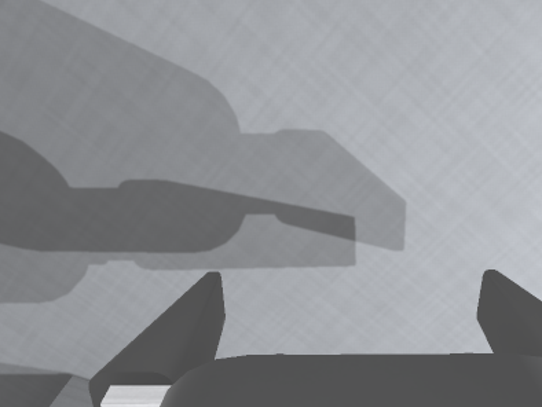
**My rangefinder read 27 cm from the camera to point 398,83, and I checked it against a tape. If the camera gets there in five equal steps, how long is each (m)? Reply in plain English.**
That would be 0.054 m.

